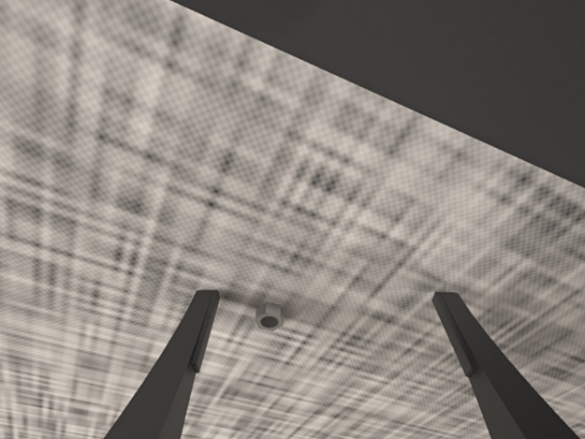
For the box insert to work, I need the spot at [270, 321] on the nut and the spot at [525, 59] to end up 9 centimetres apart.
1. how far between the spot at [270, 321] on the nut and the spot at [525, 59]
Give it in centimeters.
10.5
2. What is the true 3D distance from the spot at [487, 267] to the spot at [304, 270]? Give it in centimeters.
6.3
